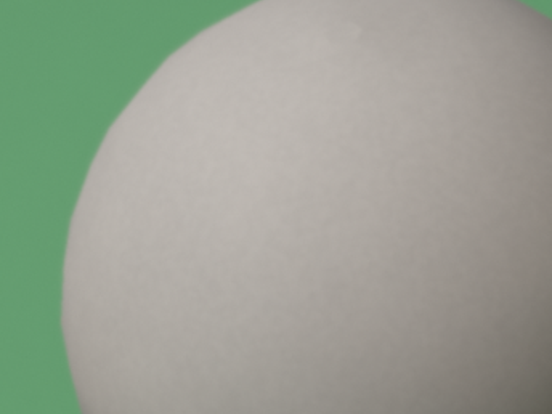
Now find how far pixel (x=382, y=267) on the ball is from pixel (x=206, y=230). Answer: 18 millimetres
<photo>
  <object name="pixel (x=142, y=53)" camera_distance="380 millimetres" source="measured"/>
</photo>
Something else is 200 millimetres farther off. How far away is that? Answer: 580 millimetres
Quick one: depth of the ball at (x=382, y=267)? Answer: 245 millimetres
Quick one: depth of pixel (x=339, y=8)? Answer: 262 millimetres
